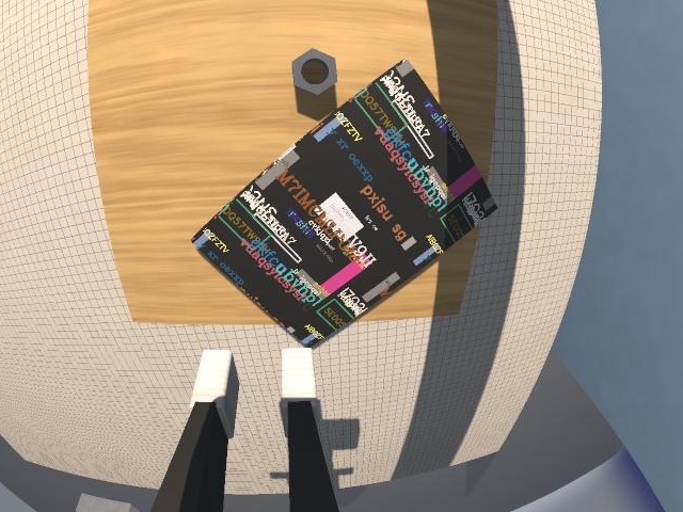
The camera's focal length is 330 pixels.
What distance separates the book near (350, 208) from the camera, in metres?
~0.217 metres
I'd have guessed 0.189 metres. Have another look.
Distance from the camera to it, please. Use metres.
~0.217 metres
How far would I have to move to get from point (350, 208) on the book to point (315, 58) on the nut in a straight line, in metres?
~0.099 metres
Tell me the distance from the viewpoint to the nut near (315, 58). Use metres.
~0.169 metres
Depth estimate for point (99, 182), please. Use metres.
~0.187 metres
